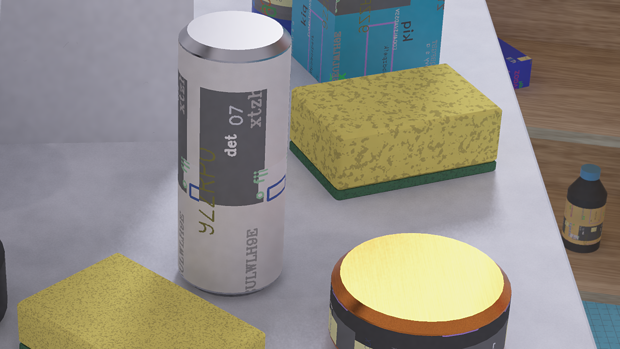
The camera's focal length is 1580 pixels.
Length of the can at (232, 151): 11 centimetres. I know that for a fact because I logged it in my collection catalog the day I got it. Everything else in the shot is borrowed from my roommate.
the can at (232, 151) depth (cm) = 58.1
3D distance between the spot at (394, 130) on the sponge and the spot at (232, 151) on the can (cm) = 11.8
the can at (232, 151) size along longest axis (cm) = 11
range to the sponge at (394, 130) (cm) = 68
